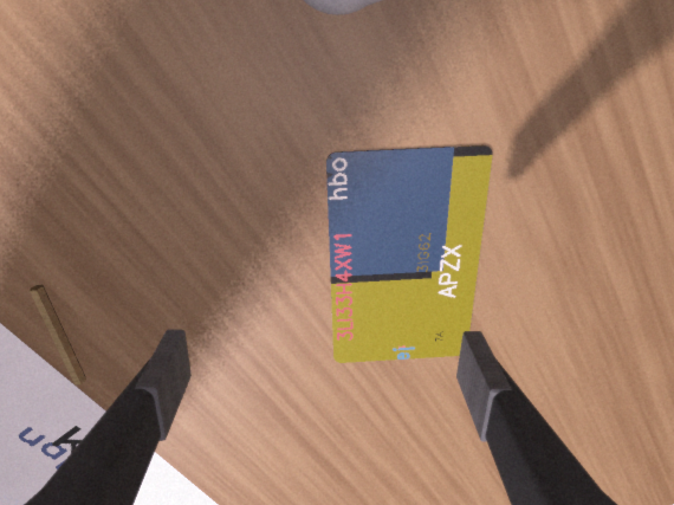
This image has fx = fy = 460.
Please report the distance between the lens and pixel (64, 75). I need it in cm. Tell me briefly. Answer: The camera sees pixel (64, 75) at a depth of 13 cm.
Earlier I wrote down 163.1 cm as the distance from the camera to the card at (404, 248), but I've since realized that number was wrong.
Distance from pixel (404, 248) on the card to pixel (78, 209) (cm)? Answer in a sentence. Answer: The 3D distance between pixel (404, 248) on the card and pixel (78, 209) comes to 11.1 cm.
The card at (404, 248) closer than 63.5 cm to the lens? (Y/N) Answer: Y
